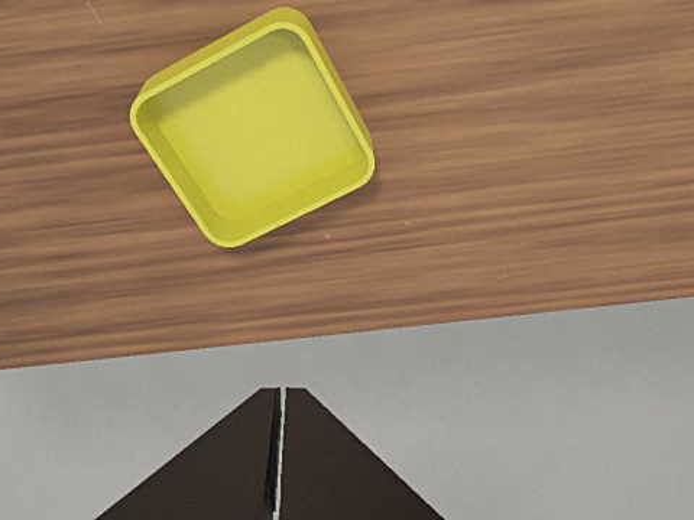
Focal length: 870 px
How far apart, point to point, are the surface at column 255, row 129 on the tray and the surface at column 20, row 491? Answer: Around 150.4 cm
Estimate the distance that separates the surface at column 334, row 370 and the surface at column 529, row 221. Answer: Around 114.3 cm
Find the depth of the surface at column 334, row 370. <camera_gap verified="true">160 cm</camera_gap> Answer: 160 cm
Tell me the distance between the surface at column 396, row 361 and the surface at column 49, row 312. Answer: Around 113.8 cm
